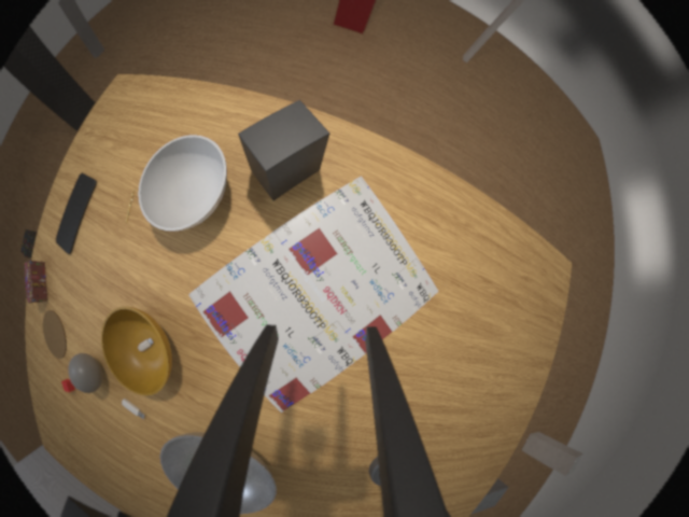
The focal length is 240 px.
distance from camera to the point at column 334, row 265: 32.5 centimeters
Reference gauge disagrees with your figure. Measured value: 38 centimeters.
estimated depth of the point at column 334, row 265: 38 centimeters
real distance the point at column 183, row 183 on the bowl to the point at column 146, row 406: 41.5 centimeters
